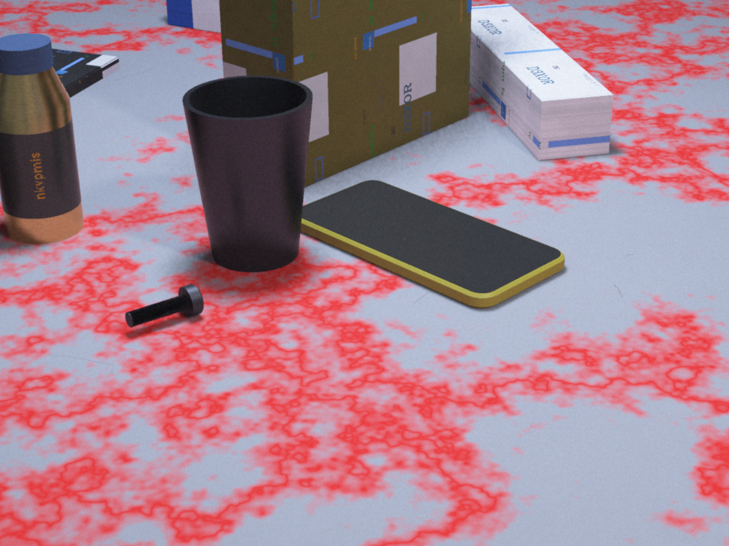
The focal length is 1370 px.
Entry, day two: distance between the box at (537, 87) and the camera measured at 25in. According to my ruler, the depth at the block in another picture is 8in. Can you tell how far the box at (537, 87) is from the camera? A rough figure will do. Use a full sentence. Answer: The box at (537, 87) has a depth from the camera of 25in.
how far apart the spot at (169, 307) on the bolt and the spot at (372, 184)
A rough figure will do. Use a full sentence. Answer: In the real scene, the spot at (169, 307) on the bolt and the spot at (372, 184) are separated by 5in, point to point.
